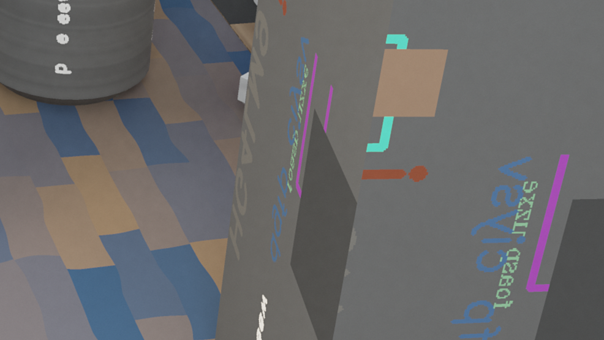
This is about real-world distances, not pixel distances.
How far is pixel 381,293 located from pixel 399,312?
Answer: roughly 7 mm
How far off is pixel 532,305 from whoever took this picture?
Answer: About 318 mm.
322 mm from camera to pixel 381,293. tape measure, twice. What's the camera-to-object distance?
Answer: Based on your figure, 322 mm.
